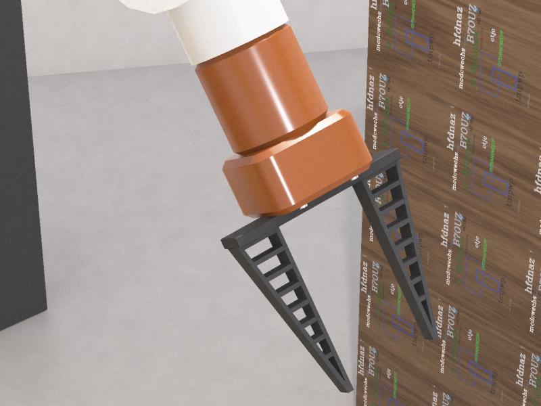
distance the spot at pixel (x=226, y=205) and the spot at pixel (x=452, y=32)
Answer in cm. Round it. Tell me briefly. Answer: Straight line: 119 cm.
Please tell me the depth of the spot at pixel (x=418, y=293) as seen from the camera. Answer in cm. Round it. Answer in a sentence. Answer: That's 89 cm.
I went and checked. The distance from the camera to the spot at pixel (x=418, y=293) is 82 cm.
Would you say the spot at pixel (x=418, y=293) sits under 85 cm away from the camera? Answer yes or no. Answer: yes
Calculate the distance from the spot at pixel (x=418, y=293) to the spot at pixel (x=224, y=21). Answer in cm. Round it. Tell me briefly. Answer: Straight line: 17 cm.
